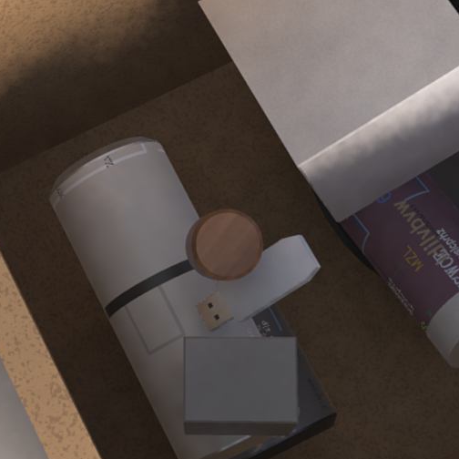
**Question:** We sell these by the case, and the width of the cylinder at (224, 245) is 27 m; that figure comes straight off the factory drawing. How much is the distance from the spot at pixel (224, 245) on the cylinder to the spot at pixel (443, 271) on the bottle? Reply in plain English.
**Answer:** Just about 109 millimeters.

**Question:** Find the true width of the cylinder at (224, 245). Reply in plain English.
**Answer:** It looks closer to 27 millimeters, so I'd double-check that 27 m.

